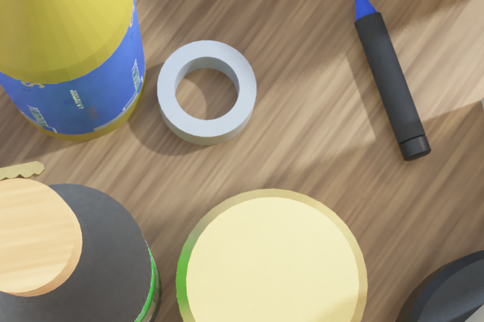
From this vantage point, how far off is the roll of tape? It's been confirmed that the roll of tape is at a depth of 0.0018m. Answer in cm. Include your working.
0.0018m can't be right, so I'll go by the picture.
Real span ≈ 4.8 cm
Edges: (157, 92), (256, 92)
Span in the image = 256 - 157 = 99 px
Focal length ≈ 980 px
Depth = focal length · real span / span in the image = 980 · 4.8 / 99 = 47.5 cm
